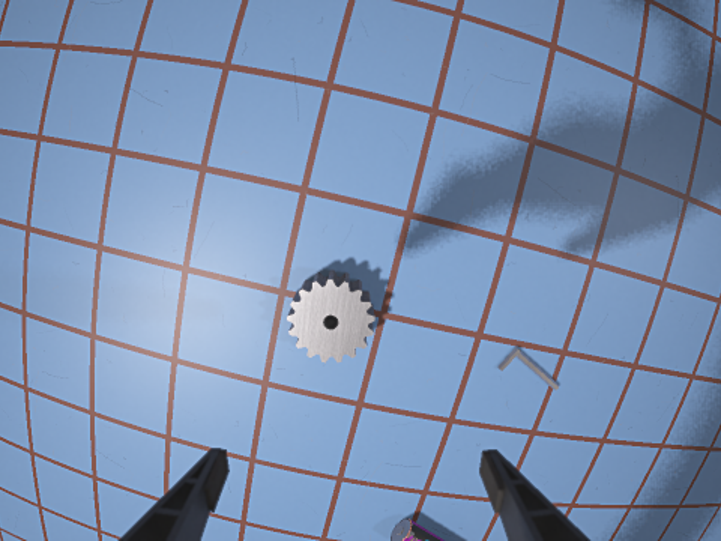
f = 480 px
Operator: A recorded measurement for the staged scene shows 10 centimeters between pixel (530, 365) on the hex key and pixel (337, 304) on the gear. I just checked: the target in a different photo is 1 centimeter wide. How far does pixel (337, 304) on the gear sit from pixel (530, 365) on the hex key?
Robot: Taking depth into account, pixel (530, 365) on the hex key and pixel (337, 304) on the gear are 10 centimeters apart.
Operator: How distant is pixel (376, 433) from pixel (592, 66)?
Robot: The distance from pixel (592, 66) to pixel (376, 433) is 20.6 centimeters.
